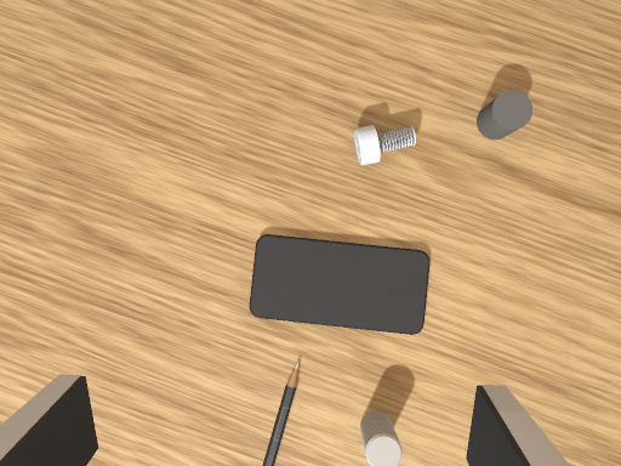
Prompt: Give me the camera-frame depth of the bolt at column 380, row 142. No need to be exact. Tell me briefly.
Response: It's roughly 12 in from the lens.

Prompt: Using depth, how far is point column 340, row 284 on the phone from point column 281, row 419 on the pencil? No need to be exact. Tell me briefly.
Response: Straight line: 5 in.

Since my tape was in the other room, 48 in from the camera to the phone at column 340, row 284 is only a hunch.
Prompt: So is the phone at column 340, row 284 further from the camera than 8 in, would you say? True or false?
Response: True.

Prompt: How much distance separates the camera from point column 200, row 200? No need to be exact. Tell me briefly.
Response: Somewhere near 13 in.

